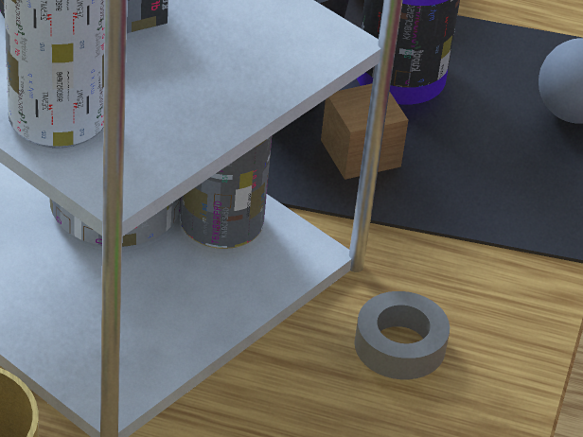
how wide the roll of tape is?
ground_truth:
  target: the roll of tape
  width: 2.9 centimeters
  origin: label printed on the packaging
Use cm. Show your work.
Physical size = 2.9 cm, as given
So the width is 2.9 cm.
